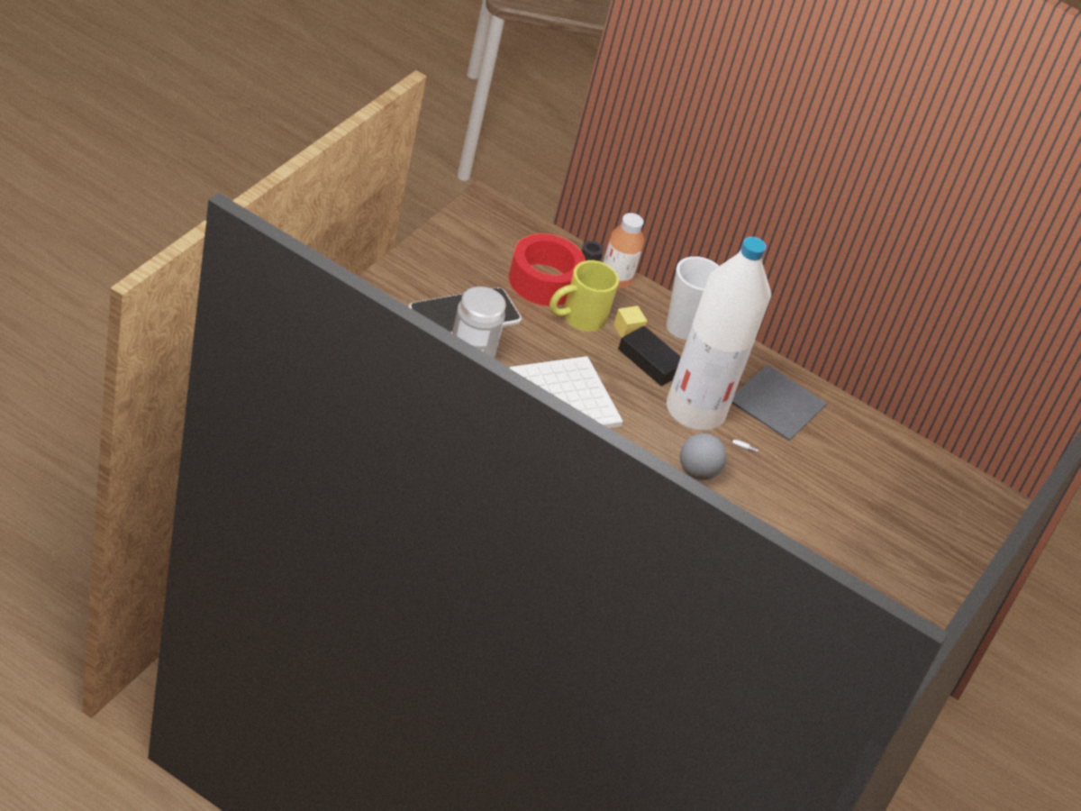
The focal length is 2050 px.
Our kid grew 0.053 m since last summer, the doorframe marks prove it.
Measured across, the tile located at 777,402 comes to 0.1 m.
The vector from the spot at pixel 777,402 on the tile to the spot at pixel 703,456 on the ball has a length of 0.2 m.
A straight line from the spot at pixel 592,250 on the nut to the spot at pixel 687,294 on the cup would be 0.2 m long.
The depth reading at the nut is 3.1 m.
